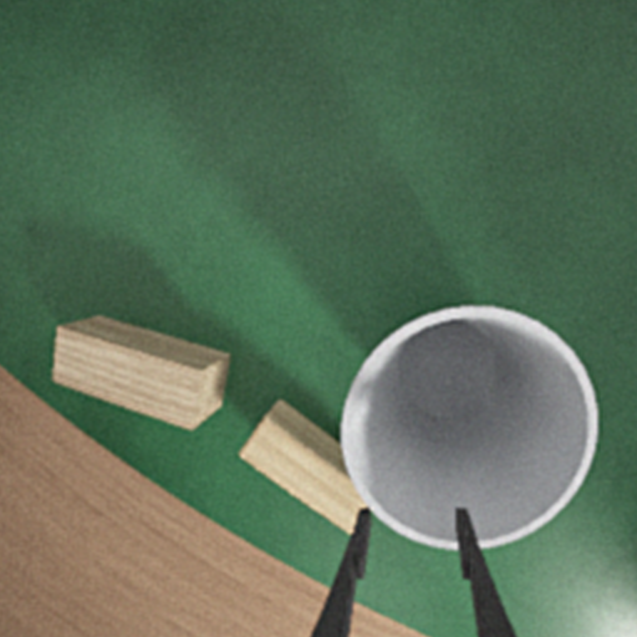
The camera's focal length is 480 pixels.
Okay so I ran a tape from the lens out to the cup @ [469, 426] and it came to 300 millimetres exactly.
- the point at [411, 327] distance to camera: 185 millimetres.
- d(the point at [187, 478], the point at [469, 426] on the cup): 229 millimetres.
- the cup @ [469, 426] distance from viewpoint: 300 millimetres.
